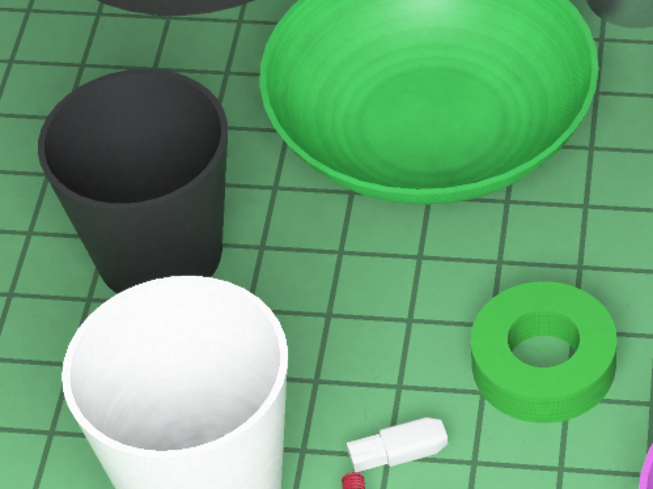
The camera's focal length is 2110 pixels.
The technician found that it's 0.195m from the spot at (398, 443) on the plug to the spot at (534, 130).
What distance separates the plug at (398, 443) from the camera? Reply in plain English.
The camera is separated from the plug at (398, 443) by 0.91m.
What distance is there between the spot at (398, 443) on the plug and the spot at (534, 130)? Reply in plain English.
The straight-line distance between the spot at (398, 443) on the plug and the spot at (534, 130) is 0.195m.
